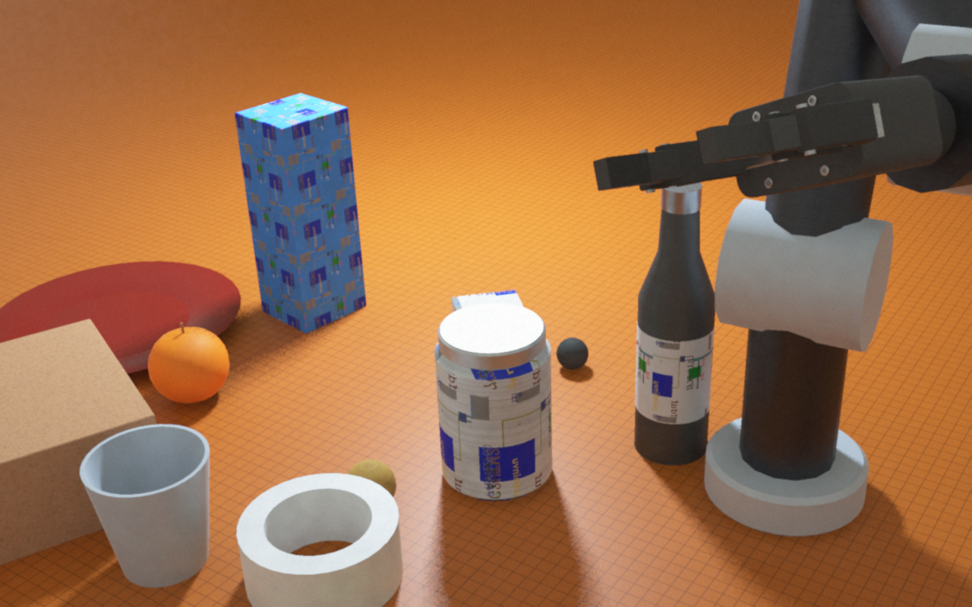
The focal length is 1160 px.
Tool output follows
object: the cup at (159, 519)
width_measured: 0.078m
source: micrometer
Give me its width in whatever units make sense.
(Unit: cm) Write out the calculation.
Actual size = 7.8 cm (your figure)
So the width is 7.8 cm.
